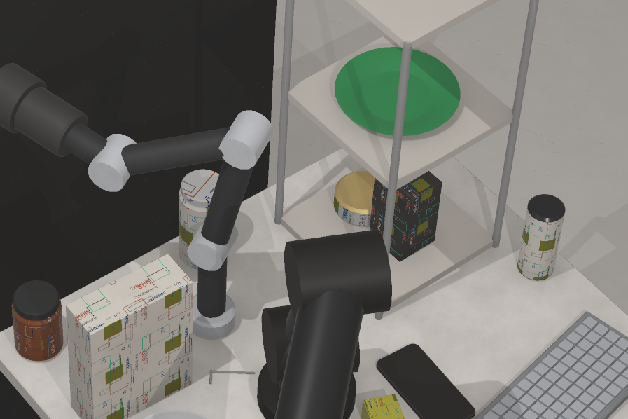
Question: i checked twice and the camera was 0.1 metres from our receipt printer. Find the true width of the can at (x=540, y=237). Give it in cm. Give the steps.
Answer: Distance from the camera: about 324.8 cm
Endpoints: (522, 234), (559, 240)
Apparent size = sqrt((559 - 522)^2 + (240 - 234)^2) = 37 px
Focal length: about 2300 px
True size = distance from the camera * apparent size / focal length = 324.8 * 37 / 2300 = 5.2 cm
